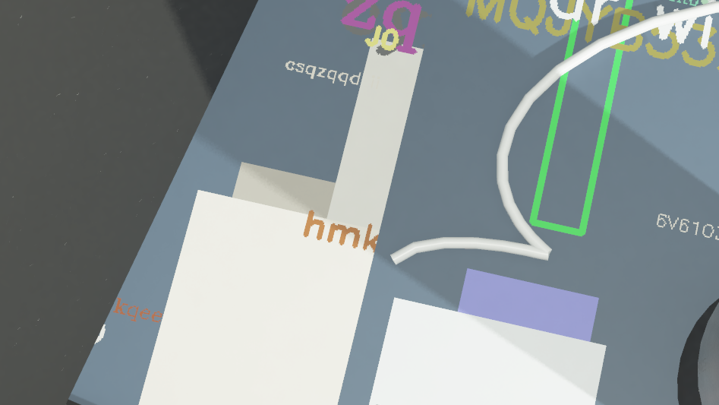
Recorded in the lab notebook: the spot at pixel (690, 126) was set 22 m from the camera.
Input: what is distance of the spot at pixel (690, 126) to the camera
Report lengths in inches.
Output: About 21.5 inches, going by the photo. Is 22 m a typo?
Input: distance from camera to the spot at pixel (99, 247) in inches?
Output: 16.4 inches
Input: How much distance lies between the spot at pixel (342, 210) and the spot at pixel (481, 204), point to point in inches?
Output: 2.1 inches
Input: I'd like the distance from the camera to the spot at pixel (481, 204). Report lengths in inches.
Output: 21.4 inches
